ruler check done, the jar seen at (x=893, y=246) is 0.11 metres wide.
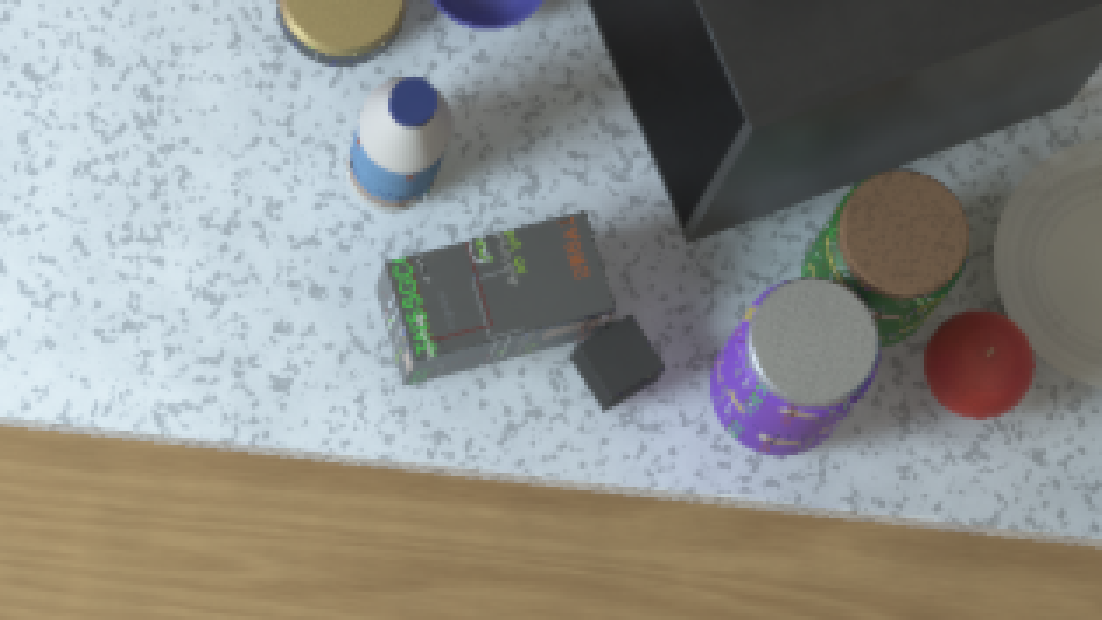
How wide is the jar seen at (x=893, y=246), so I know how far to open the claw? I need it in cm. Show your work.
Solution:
True span ≈ 11.0 cm, as given
Answer: 11.0 cm
